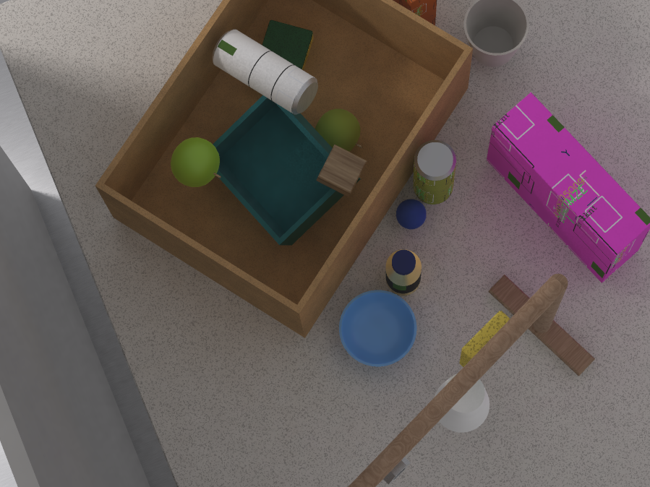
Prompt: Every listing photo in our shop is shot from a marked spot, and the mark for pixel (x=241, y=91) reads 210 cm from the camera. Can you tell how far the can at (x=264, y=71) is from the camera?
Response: That's 197 cm.

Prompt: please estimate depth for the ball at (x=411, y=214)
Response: 204 cm.

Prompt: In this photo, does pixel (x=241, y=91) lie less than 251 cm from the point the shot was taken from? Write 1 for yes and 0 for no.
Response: 1

